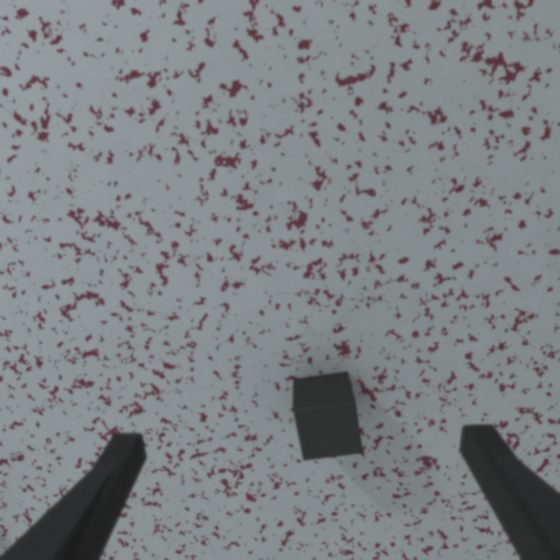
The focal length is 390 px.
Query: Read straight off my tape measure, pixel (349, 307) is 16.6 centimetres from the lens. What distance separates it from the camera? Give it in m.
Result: 0.166 m
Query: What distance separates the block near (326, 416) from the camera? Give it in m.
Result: 0.153 m
